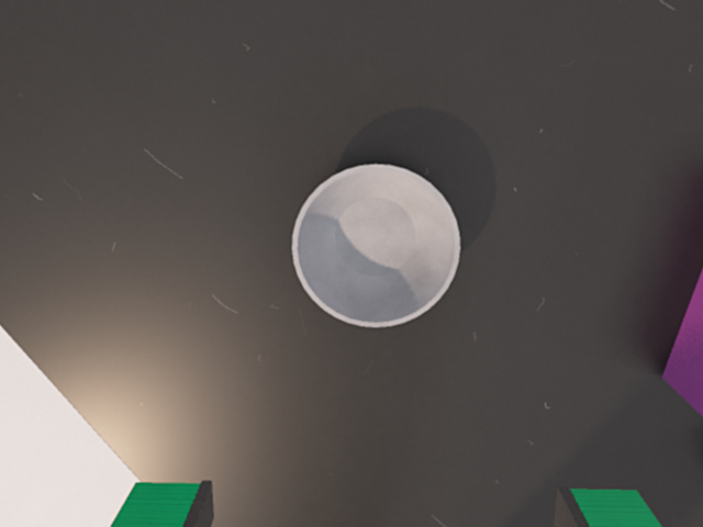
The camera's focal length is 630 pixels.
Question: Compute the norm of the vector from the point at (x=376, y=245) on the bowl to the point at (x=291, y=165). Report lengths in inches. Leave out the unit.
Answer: 2.9

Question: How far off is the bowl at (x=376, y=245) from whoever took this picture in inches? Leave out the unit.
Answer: 15.8

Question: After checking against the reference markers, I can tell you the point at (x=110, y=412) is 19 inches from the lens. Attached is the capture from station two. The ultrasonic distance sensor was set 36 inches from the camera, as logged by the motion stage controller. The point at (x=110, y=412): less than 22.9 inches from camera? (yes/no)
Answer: yes

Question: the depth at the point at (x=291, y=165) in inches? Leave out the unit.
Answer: 16.9

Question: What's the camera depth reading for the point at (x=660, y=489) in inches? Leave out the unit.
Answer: 19.2

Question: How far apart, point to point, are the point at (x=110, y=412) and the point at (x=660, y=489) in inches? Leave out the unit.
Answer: 17

